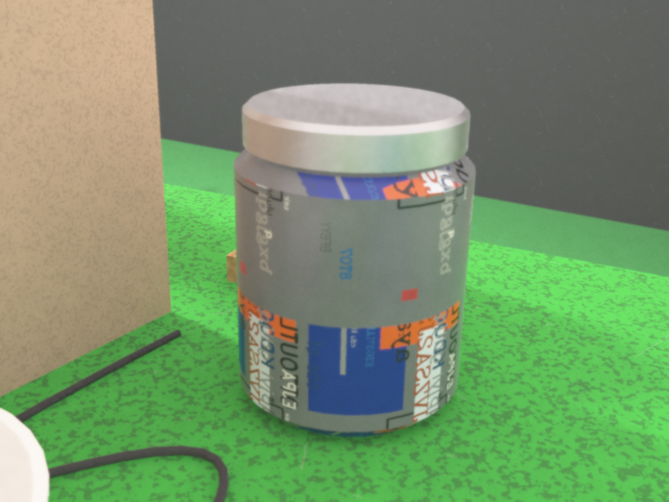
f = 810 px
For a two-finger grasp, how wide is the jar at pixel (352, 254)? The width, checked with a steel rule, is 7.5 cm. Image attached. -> 7.5 cm
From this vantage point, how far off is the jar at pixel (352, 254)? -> 23.5 cm
